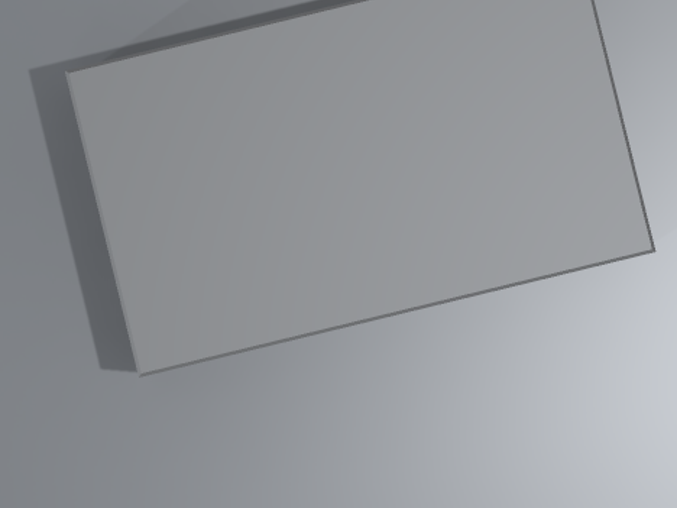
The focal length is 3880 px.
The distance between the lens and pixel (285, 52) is 86.7cm.
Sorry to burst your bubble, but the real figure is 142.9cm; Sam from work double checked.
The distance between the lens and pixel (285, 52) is 142.9cm.
